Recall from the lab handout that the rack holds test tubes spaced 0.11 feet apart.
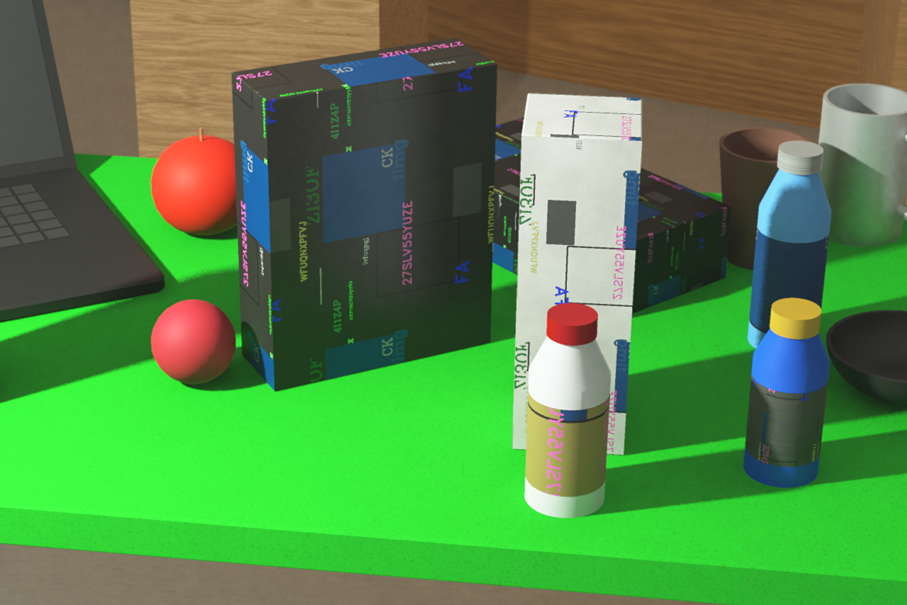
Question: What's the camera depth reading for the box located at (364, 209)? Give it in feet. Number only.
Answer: 4.3

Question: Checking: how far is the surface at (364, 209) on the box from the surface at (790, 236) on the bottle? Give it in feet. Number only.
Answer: 1

